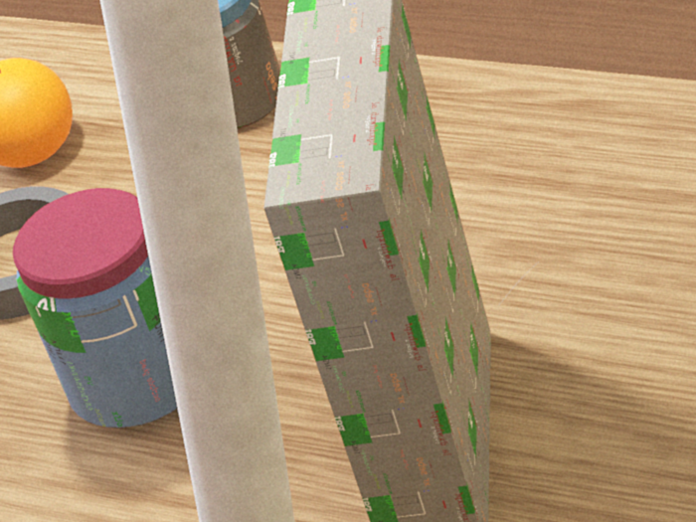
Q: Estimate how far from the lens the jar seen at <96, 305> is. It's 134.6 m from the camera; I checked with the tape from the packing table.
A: 134.6 m can't be right. It looks like about 134.6 cm.
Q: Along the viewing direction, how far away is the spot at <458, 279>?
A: Roughly 130.8 cm from the viewpoint.
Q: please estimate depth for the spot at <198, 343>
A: Maybe 100.2 cm.
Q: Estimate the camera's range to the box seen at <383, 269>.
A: Around 114 cm.
